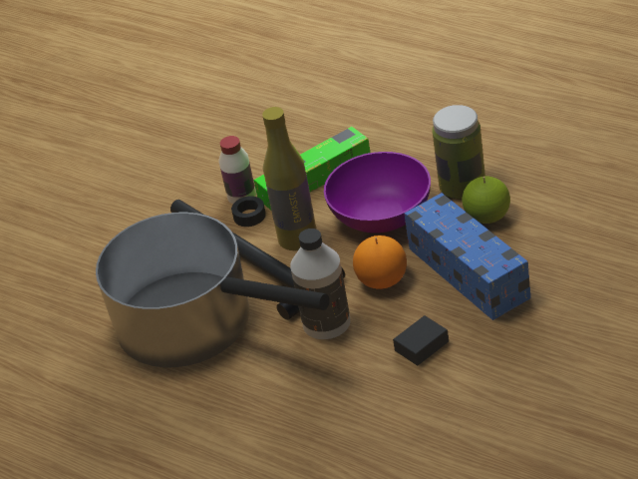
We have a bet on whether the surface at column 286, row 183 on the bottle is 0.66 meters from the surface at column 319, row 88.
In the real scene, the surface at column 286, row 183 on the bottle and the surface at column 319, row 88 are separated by 0.42 meters, point to point.
